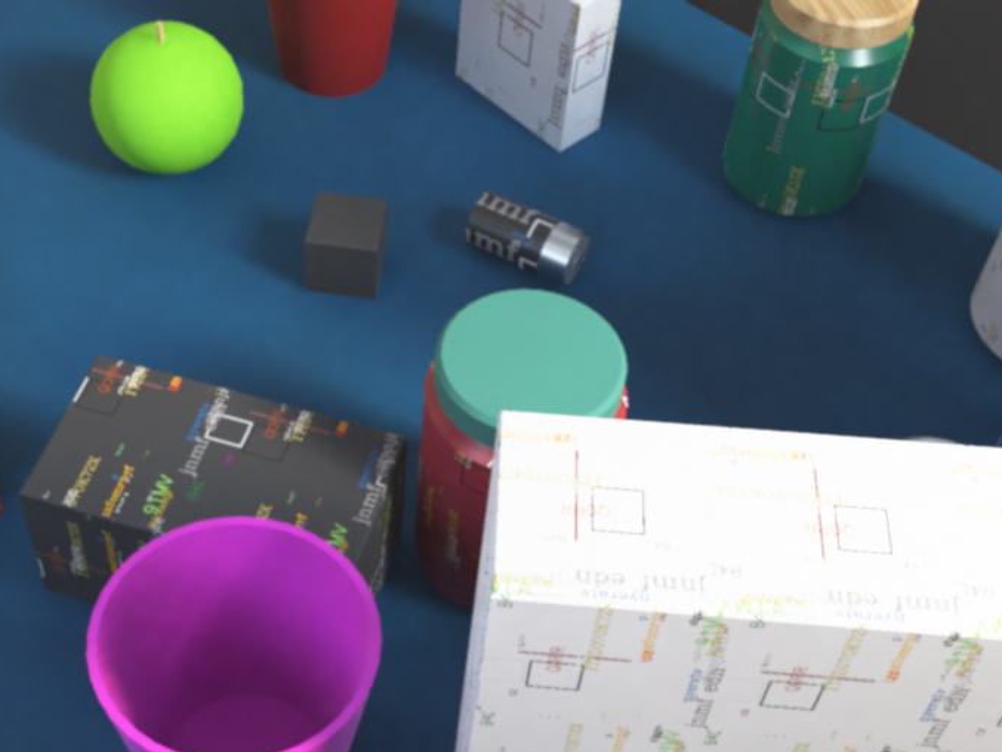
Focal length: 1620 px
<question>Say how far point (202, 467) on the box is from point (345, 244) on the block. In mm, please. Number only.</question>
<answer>156</answer>
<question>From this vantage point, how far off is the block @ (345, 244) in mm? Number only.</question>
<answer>693</answer>
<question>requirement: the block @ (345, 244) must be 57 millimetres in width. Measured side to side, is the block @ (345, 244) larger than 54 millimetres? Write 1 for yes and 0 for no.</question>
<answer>0</answer>
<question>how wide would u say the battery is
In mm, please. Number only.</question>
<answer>24</answer>
